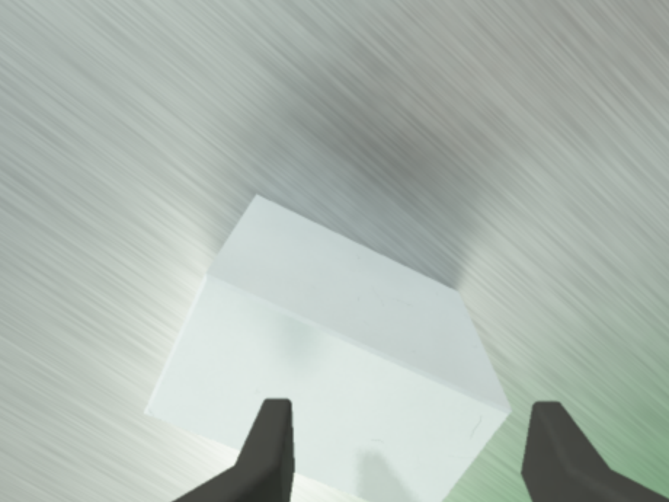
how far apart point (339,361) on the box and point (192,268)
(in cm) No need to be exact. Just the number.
8
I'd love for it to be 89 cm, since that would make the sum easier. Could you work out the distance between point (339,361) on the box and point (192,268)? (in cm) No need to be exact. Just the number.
8
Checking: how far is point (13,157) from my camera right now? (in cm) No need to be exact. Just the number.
16
